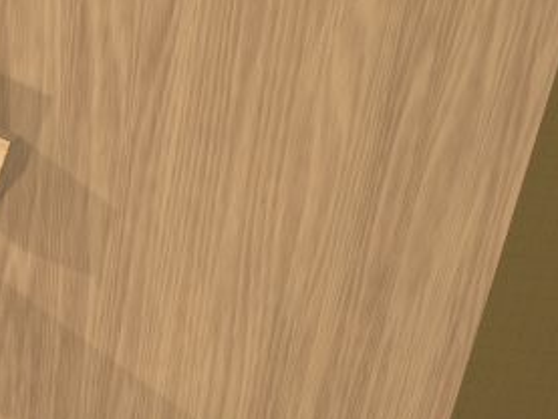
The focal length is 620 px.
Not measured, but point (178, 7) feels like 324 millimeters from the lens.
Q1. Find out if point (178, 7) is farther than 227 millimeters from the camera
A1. yes

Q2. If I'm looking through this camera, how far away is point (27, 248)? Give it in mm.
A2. 332 millimeters

